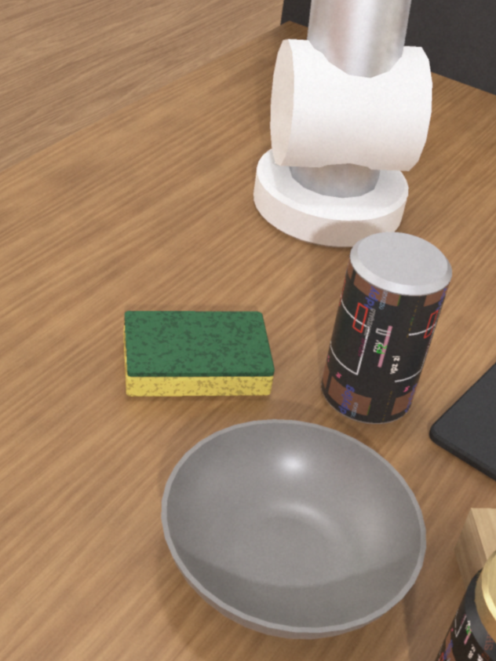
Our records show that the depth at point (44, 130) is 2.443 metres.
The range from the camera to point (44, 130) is 2.443 metres.
